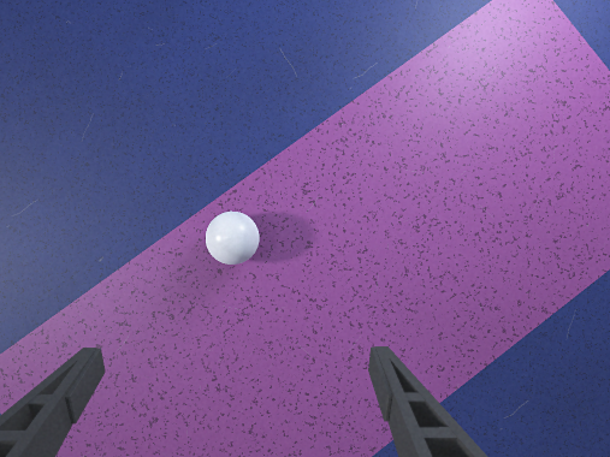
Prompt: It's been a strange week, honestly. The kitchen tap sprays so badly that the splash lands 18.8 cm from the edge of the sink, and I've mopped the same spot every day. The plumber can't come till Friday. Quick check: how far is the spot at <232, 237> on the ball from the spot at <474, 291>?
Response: Roughly 21.2 cm in a straight line.

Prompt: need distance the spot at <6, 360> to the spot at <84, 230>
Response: ~12.4 cm

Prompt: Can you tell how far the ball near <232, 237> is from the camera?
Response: About 29.4 cm.

